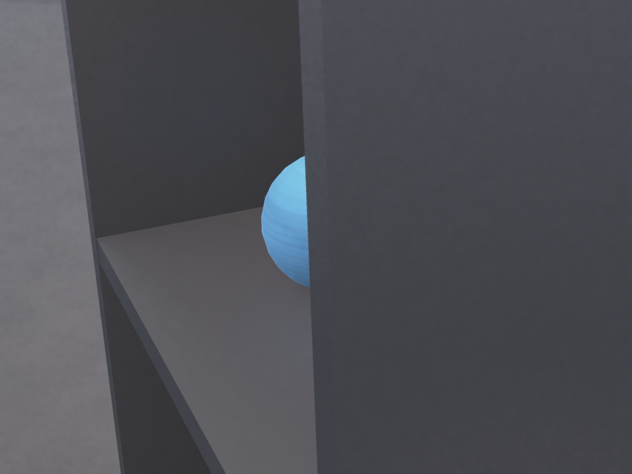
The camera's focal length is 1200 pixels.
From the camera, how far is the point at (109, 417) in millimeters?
The point at (109, 417) is at a depth of 838 mm.
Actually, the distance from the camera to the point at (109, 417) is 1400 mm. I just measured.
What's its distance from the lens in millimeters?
The point at (109, 417) has a depth from the camera of 1400 mm.
